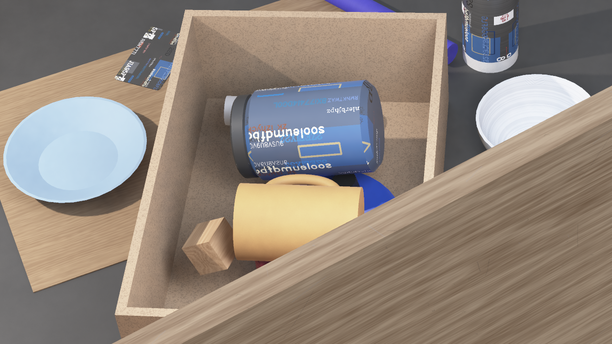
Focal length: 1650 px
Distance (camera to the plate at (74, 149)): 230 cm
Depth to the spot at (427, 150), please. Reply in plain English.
The distance from the camera to the spot at (427, 150) is 203.1 cm.

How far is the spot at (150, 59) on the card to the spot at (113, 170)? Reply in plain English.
From the spot at (150, 59) on the card to the spot at (113, 170) it is 22.3 cm.

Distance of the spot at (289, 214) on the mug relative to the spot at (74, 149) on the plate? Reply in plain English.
The straight-line distance between the spot at (74, 149) on the plate and the spot at (289, 214) on the mug is 44.7 cm.

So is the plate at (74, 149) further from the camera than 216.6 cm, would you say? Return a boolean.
true

